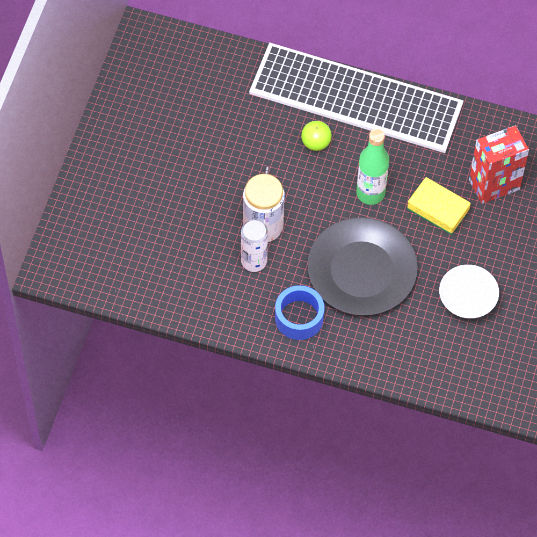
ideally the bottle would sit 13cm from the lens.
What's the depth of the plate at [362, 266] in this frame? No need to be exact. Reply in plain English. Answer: The camera is 452cm from the plate at [362, 266].
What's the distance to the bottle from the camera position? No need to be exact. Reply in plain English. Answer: The bottle sits about 446cm away.
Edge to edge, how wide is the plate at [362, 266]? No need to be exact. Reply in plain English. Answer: 22cm wide.
